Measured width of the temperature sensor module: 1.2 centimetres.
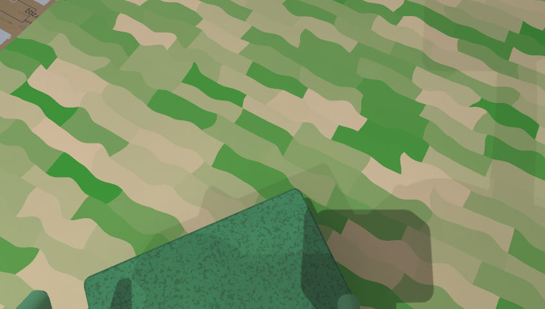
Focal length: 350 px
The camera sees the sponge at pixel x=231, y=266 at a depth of 15.4 centimetres.
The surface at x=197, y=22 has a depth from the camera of 25.9 centimetres.
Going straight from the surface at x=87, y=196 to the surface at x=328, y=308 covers 15 centimetres.
